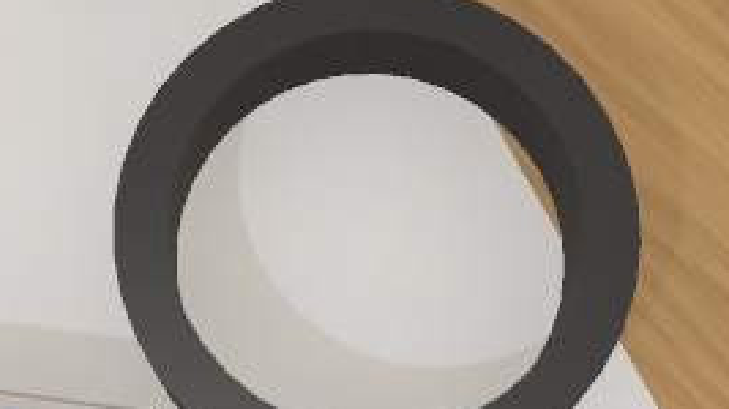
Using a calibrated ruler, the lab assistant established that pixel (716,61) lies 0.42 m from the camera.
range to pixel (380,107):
0.41 m
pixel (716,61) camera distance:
0.42 m
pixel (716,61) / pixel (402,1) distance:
0.09 m
